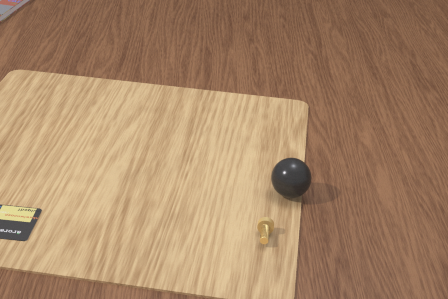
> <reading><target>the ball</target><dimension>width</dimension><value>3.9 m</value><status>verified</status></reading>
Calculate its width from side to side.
It looks closer to 3.9 cm, so I'd double-check that 3.9 m.
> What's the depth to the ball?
81.5 cm
